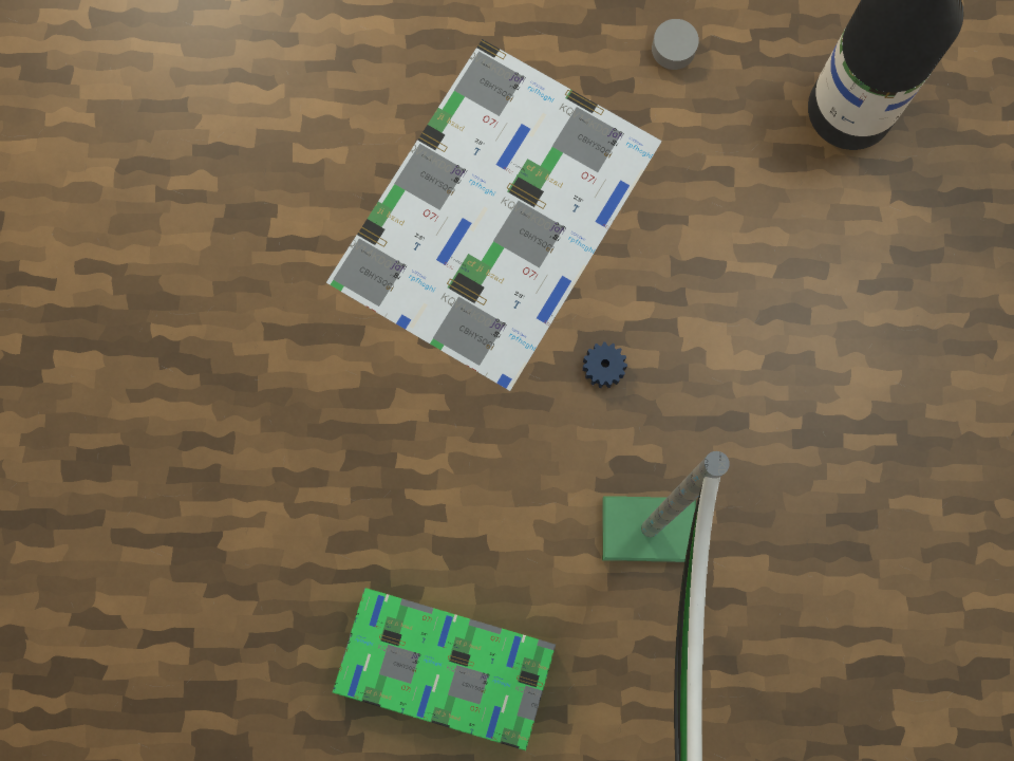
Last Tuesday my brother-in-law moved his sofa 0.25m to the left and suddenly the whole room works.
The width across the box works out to 0.1m.
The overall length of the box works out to 0.18m.
